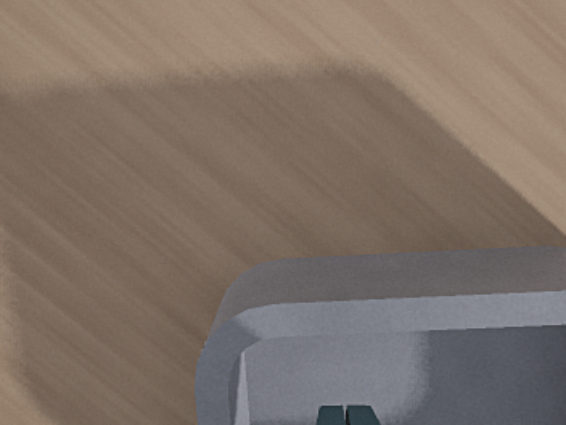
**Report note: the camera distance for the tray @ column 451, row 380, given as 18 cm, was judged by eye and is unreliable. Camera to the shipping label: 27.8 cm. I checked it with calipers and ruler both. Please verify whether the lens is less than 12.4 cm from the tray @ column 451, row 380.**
No.

